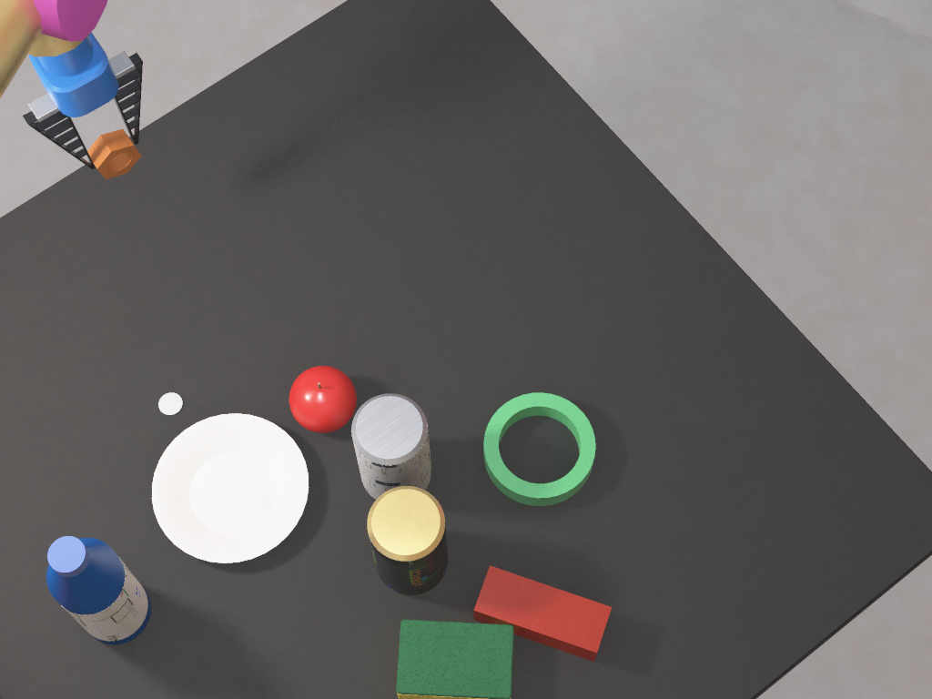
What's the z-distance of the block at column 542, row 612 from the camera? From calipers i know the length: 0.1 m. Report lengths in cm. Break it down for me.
Real span ≈ 10.0 cm (as stated)
Edges: (480, 592), (602, 634)
Span in the image = √((602 - 480)² + (634 - 592)²) = 129 px
Focal length ≈ 1550 px
Distance = focal length · real span / span in the image = 1550 · 10.0 / 129 = 120.2 cm
